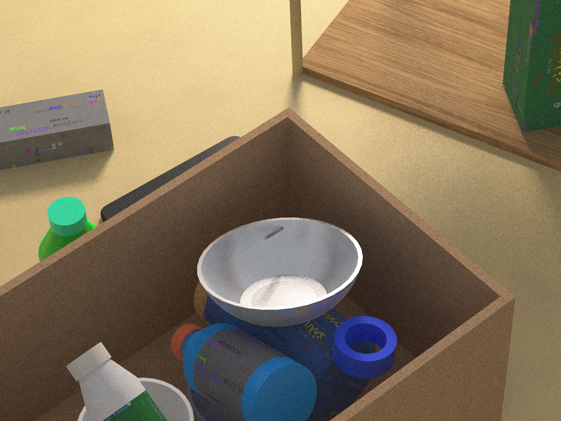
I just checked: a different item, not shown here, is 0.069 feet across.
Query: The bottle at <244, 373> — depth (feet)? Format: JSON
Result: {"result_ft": 4}
